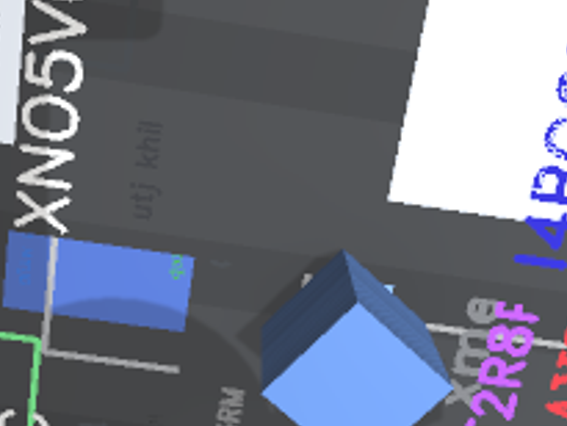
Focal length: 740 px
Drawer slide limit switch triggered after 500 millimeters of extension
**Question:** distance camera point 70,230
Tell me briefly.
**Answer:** Approximately 173 millimeters.

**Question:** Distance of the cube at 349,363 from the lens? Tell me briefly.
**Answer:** I'd say 154 millimeters.

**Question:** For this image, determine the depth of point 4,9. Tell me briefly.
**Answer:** The depth is 155 millimeters.

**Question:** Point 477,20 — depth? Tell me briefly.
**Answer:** I'd say 159 millimeters.

